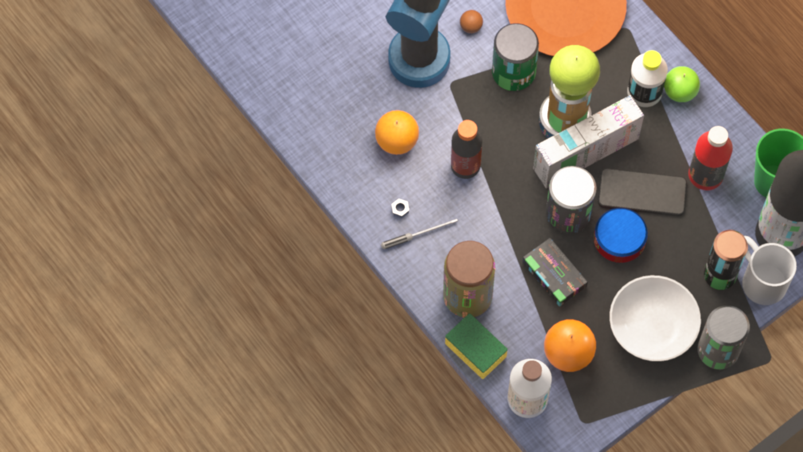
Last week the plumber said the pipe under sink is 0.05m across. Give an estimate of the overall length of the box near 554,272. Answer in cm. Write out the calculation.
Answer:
Distance ≈ 339.1 cm
Endpoints: (535, 248), (574, 295)
Size in pixels = √((574 - 535)² + (295 - 248)²) = 61 px
Focal length ≈ 2120 px
Physical size = distance × size in pixels / focal length = 339.1 × 61 / 2120 = 9.8 cm
